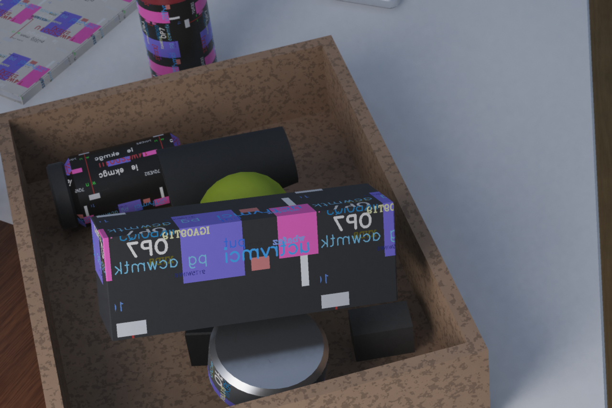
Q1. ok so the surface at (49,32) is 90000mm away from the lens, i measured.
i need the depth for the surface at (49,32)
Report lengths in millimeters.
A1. About 1500mm, going by the photo. Is 90000mm a typo?

